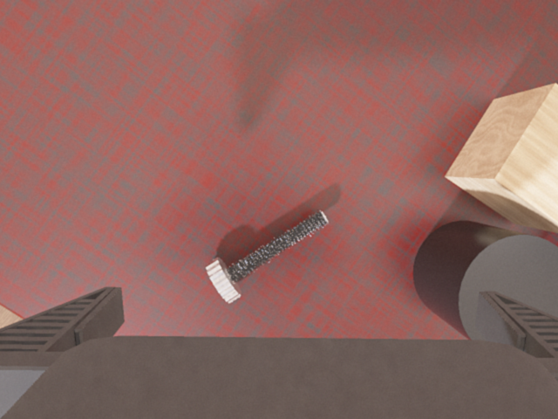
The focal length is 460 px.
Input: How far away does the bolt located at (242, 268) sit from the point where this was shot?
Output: 192 millimeters
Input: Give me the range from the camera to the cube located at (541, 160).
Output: 166 millimeters
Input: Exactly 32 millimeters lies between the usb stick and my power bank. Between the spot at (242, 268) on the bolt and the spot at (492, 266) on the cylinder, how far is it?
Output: 97 millimeters
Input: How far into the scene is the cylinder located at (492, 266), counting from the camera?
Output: 165 millimeters
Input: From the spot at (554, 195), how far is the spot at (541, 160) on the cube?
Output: 14 millimeters
